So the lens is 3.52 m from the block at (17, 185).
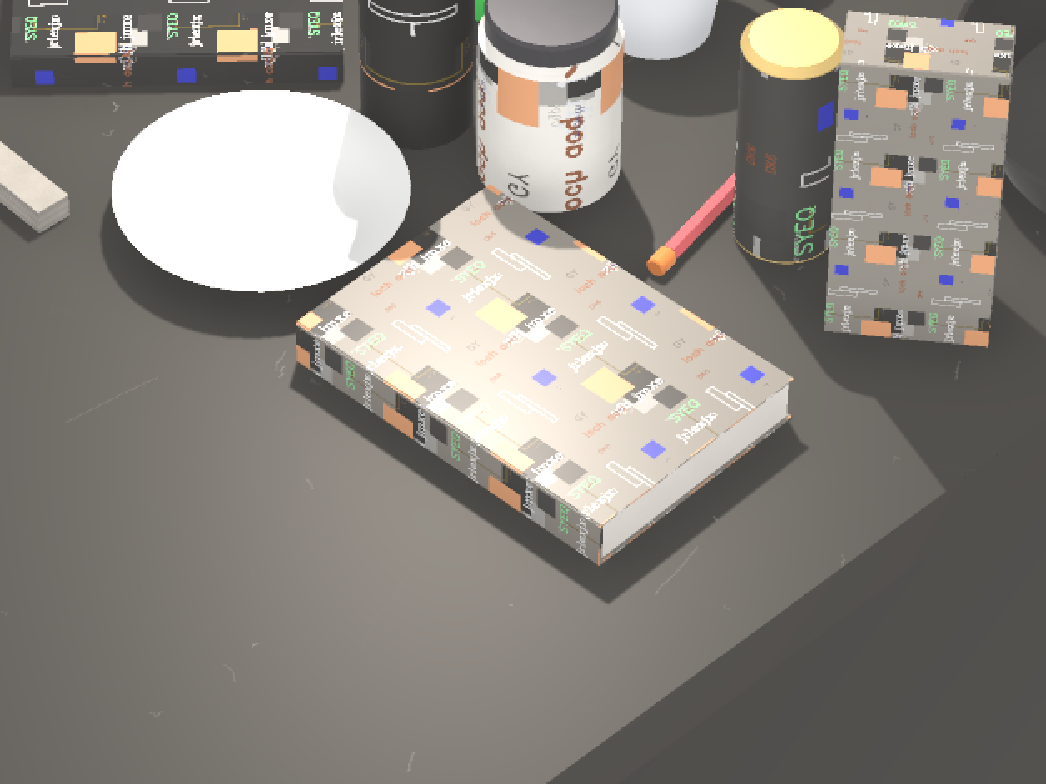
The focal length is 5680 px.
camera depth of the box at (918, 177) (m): 3.33
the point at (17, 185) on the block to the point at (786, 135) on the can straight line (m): 0.48
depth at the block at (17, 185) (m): 3.52
